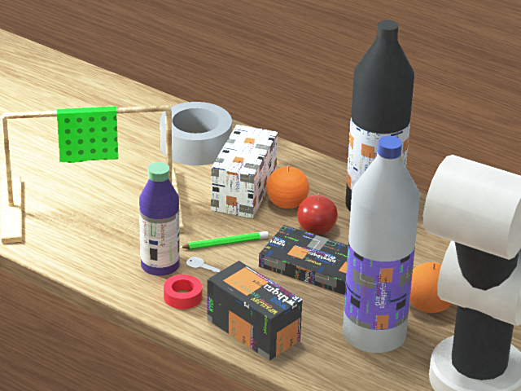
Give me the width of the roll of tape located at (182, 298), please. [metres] ~0.05 metres
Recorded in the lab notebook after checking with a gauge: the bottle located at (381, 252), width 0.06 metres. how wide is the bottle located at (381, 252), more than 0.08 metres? No
